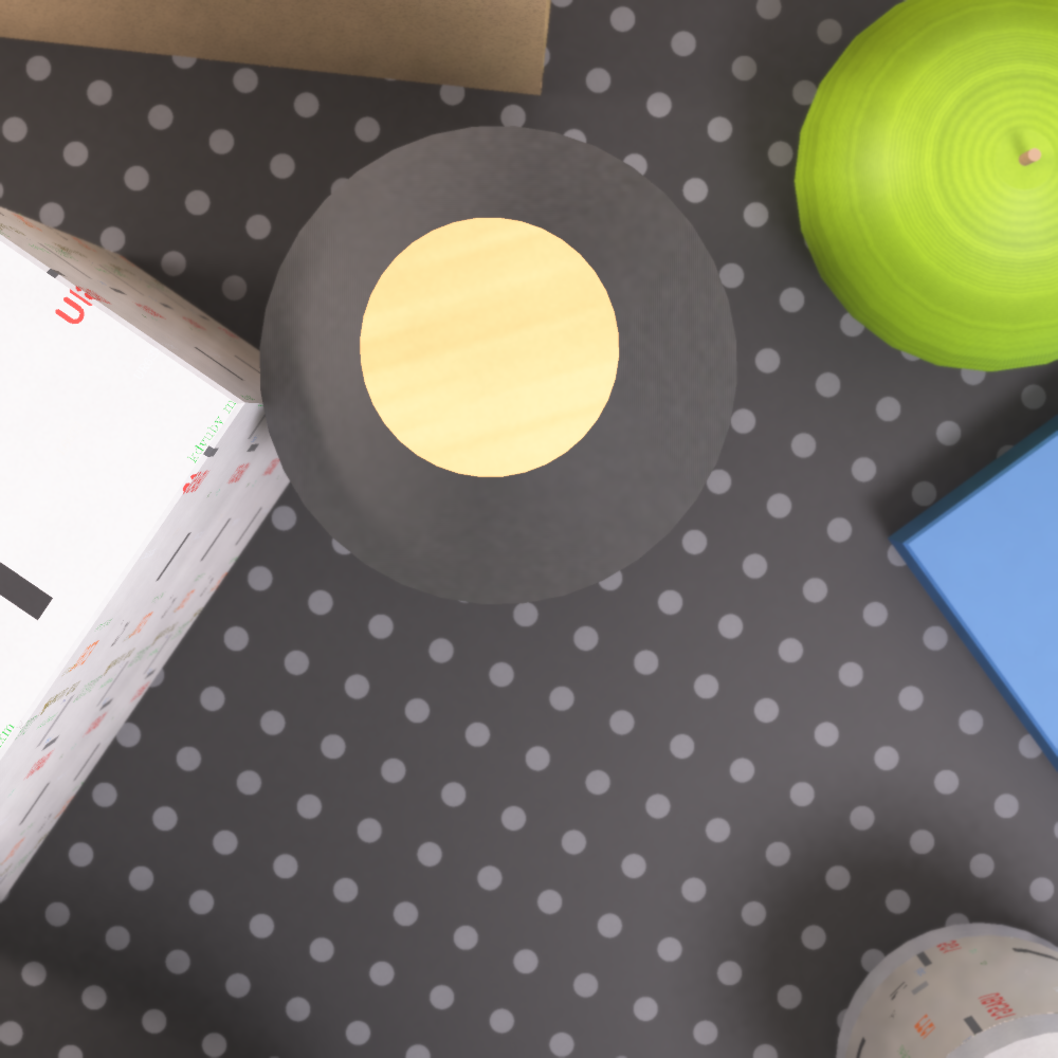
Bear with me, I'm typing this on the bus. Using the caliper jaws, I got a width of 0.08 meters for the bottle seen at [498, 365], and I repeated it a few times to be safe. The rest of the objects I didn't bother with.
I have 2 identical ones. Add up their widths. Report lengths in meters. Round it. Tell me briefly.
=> That comes to 0.16 meters.
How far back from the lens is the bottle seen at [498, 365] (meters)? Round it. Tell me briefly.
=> The camera is 0.33 meters from the bottle seen at [498, 365].
